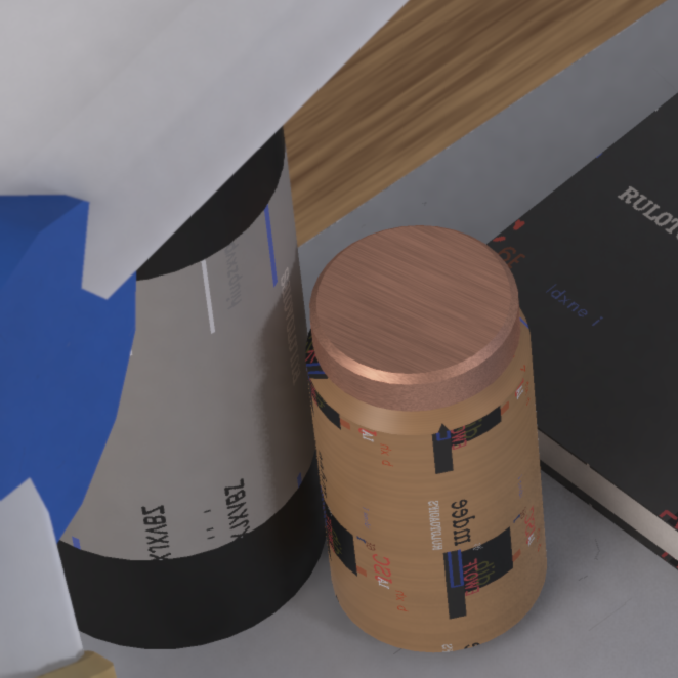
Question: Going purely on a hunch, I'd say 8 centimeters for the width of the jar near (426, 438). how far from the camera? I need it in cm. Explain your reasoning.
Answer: Physical size ≈ 5.9 cm
Opposite edges: (315, 447), (537, 430)
Size in the image = √((537 − 315)² + (447 − 430)²) = 223 px
Focal length ≈ 6010 px
Depth = focal length × physical size / size in the image = 6010 × 5.9 / 223 = 159.0 cm
